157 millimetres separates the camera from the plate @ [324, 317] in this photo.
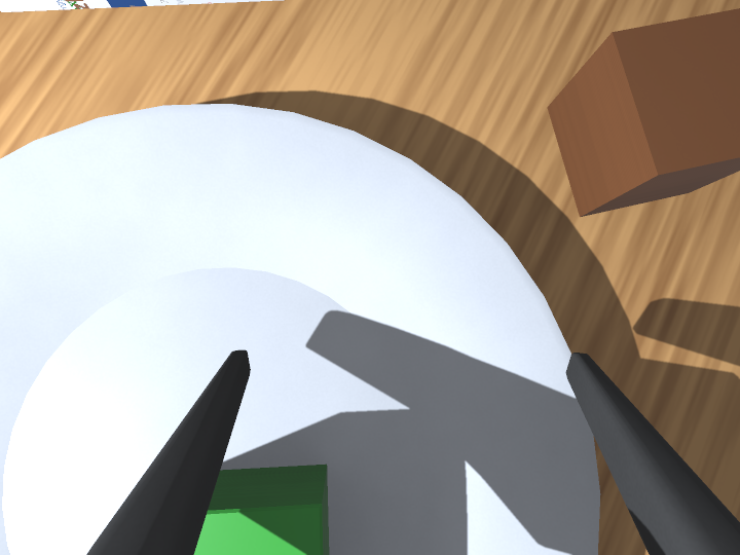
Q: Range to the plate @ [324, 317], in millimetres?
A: 157 millimetres
